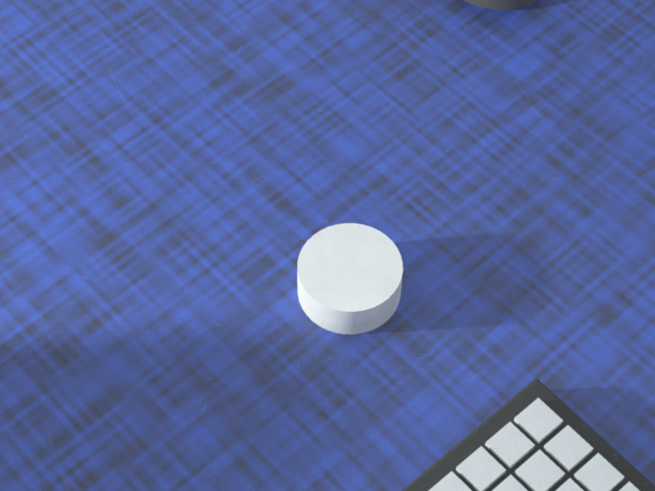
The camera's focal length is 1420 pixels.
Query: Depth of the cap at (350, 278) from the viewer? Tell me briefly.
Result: Estimated at 27.6 inches.
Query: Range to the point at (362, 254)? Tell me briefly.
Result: About 27.9 inches from the camera.
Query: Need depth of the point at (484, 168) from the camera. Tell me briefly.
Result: The depth is 30.2 inches.
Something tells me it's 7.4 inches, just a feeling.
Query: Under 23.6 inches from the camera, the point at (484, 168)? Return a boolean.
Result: False
